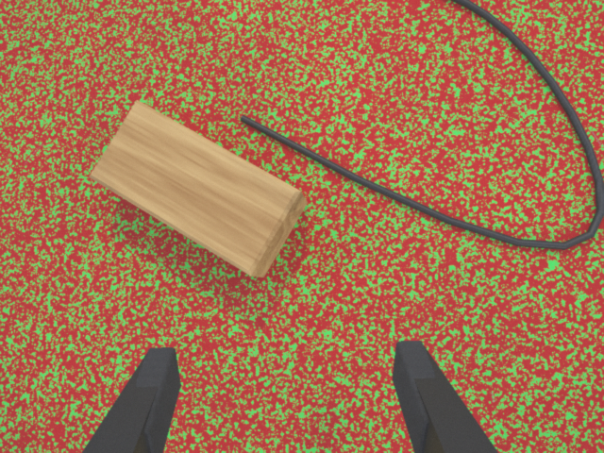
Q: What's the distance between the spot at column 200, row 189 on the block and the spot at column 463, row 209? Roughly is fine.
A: 11 cm.
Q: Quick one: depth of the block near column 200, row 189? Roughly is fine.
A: 18 cm.
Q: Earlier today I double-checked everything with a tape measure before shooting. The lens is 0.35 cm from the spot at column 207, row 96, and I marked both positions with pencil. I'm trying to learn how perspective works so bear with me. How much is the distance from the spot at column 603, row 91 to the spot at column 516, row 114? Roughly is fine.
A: 4 cm.
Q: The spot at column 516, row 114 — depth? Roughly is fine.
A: 19 cm.
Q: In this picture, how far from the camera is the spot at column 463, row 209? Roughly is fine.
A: 19 cm.
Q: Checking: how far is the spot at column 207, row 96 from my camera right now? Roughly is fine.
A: About 21 cm, going by the photo. Is 0.35 cm a typo?
